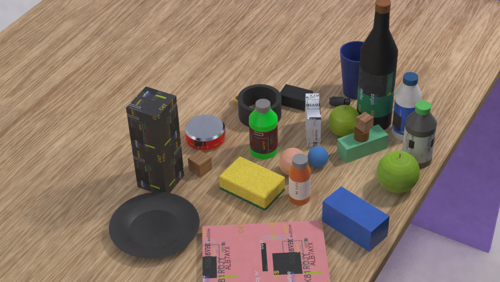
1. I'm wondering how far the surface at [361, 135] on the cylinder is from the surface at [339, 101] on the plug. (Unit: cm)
17cm
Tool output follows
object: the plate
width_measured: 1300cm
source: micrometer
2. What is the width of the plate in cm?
I think there's been a mix-up: it looks like 17cm, not 1300cm.
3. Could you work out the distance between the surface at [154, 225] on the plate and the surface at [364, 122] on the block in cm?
47cm
